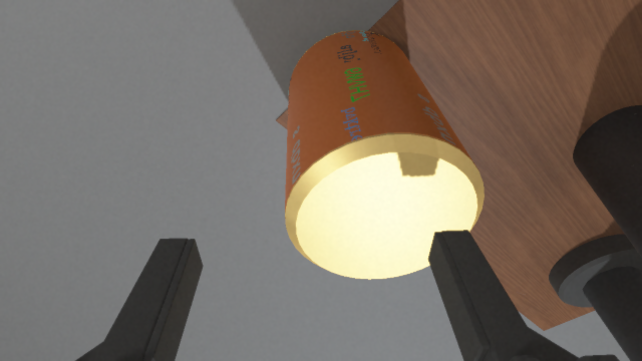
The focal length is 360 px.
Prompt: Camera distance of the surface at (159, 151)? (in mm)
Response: 237 mm

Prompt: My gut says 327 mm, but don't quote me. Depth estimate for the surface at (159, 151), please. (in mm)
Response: 237 mm

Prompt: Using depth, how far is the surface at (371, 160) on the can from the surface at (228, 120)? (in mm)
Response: 139 mm

